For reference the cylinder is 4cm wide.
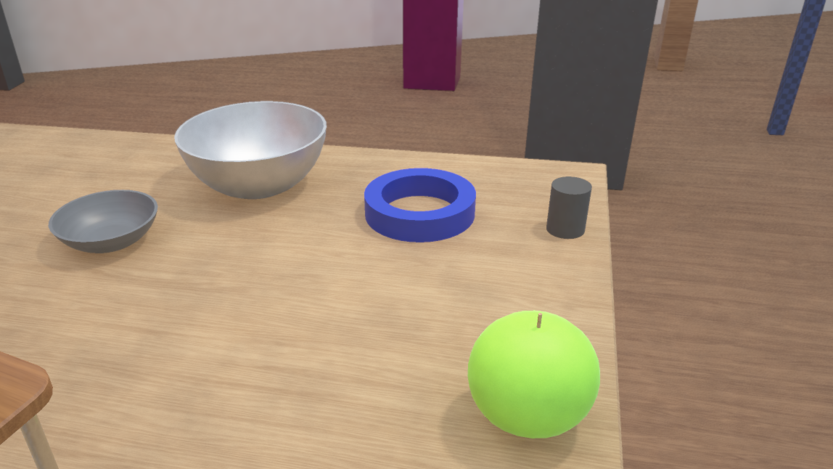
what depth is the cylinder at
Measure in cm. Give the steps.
True size = 4.0 cm (as stated)
Endpoints: (549, 204), (588, 210)
Apparent size = √((588 − 549)² + (210 − 204)²) = 39 px
Focal length ≈ 730 px
Distance from the camera = focal length × true size ÷ apparent size = 730 × 4.0 ÷ 39 = 74.9 cm
